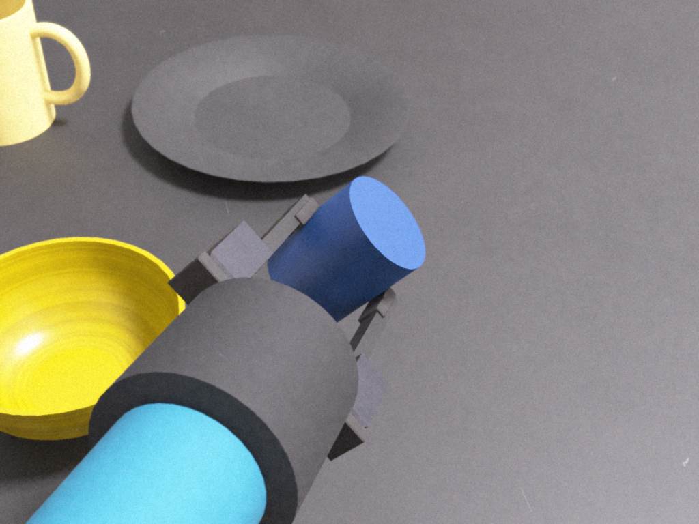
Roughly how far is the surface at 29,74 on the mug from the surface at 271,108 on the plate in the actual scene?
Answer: Estimated: 180mm.
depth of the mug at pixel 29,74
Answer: The camera is 621mm from the mug at pixel 29,74.
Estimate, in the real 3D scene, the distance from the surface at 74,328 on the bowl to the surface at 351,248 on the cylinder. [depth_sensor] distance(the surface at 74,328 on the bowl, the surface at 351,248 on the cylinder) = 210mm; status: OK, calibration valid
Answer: You said it's 210mm.
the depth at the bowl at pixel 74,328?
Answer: The camera is 496mm from the bowl at pixel 74,328.
